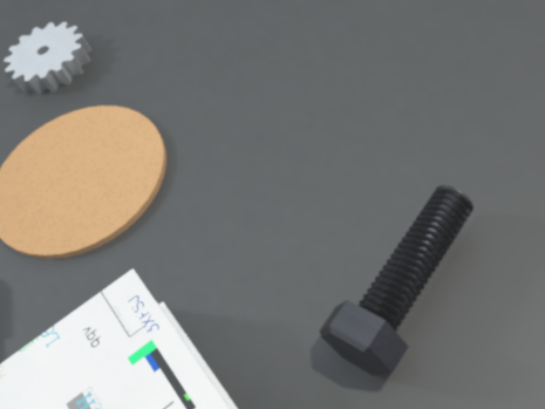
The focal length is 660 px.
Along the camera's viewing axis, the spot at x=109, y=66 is 431 millimetres out.
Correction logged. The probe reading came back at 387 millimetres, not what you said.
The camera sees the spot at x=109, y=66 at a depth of 387 millimetres.
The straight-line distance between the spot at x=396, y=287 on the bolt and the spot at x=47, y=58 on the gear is 252 millimetres.
